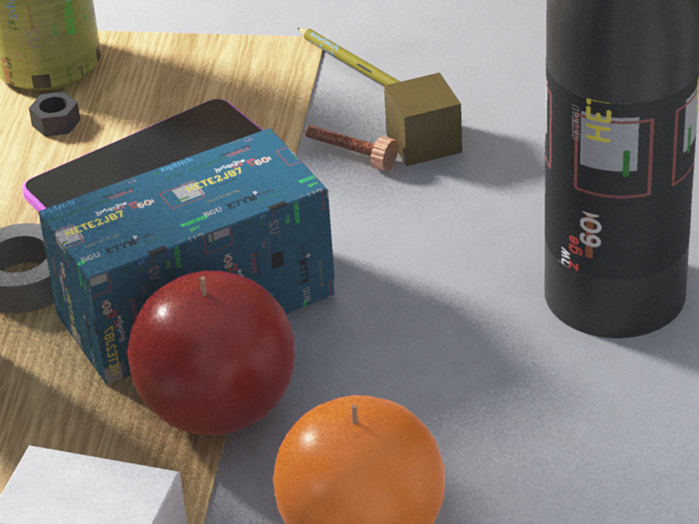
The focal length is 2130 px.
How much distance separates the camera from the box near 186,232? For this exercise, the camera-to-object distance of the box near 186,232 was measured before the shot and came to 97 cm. 97 cm.
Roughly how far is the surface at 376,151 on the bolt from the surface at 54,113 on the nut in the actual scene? 17.8 cm.
